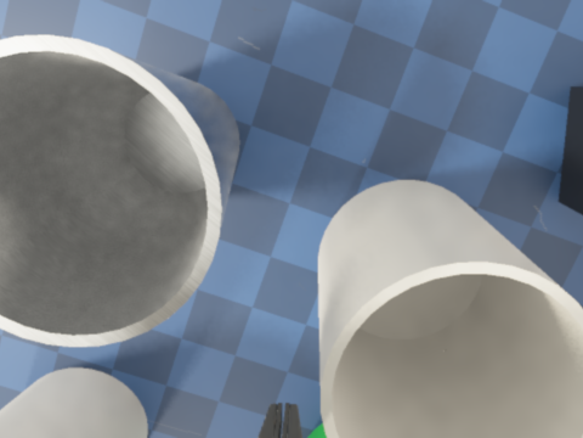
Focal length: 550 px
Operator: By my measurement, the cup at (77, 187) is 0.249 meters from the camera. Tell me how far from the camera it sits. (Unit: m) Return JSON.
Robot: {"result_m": 0.249}
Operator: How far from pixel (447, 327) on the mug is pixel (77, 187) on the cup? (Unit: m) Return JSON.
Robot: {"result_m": 0.216}
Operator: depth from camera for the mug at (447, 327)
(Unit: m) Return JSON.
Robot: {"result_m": 0.321}
